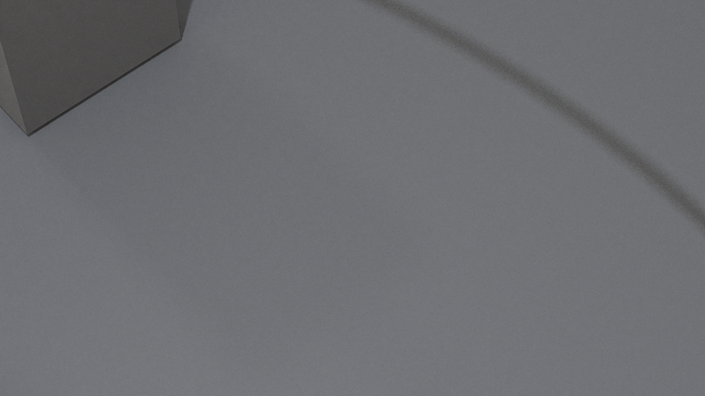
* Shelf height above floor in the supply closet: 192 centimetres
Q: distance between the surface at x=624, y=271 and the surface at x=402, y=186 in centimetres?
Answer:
7
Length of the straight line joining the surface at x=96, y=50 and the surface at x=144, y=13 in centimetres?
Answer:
2
